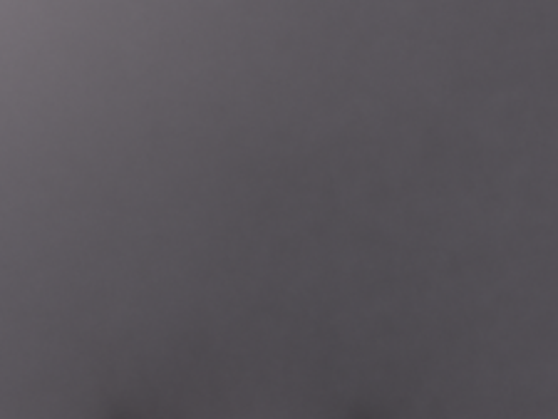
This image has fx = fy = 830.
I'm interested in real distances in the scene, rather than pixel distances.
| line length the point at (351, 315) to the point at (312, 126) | 1.2 in |
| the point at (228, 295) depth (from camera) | 5 in |
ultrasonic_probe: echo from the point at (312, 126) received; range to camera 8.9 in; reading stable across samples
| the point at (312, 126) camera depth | 8.9 in |
